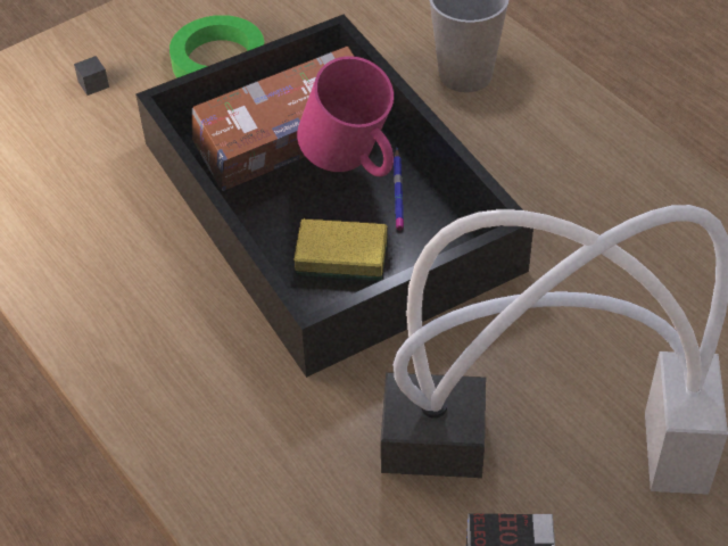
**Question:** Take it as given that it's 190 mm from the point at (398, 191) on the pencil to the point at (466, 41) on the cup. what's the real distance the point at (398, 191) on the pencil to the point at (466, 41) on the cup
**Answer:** 190 mm

